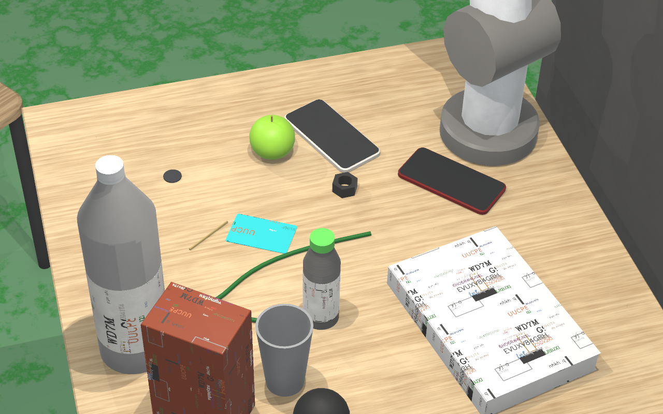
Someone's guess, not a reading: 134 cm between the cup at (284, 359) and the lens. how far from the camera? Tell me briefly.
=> The camera is 151 cm from the cup at (284, 359).
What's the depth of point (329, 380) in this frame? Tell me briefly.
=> Roughly 159 cm.
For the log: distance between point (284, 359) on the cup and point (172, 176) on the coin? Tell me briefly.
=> Approximately 43 cm.
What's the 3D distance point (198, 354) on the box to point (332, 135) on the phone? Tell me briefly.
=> Somewhere around 57 cm.
